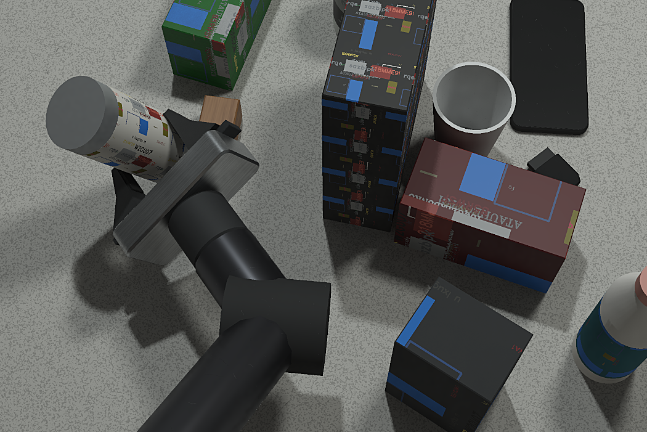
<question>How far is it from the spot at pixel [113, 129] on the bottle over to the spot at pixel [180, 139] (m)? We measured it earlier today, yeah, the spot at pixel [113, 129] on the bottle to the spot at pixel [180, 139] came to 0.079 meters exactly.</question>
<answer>0.079 meters.</answer>
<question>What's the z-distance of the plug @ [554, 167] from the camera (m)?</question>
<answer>About 0.882 meters.</answer>
